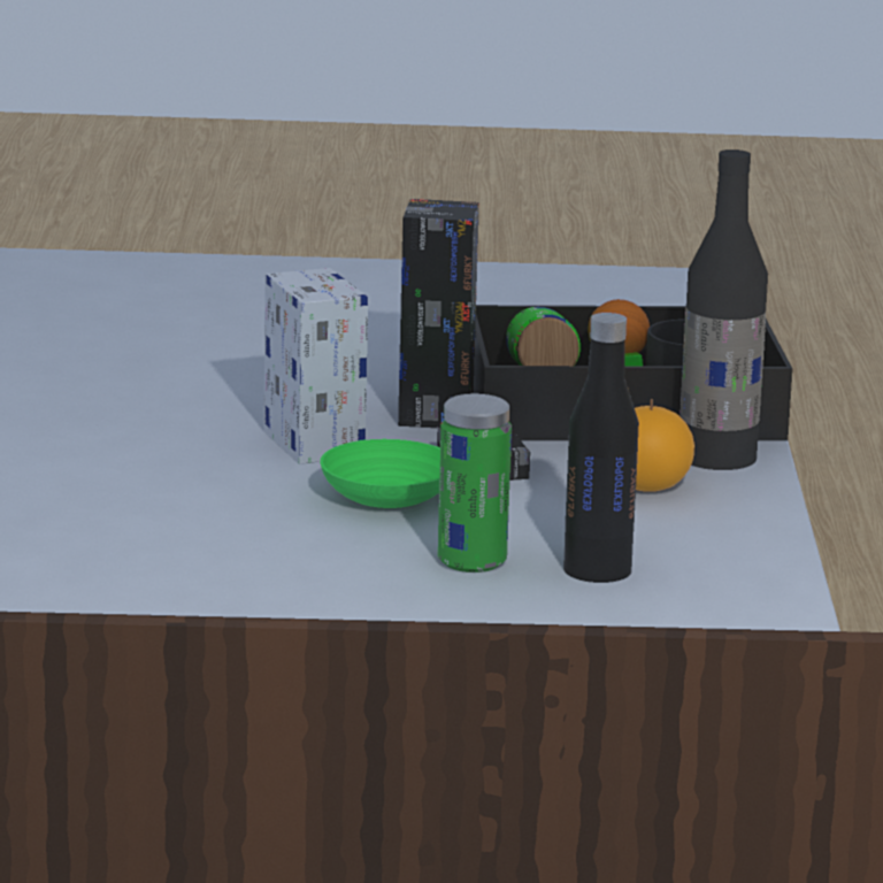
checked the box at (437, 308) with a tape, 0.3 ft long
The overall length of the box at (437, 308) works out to 0.3 ft.
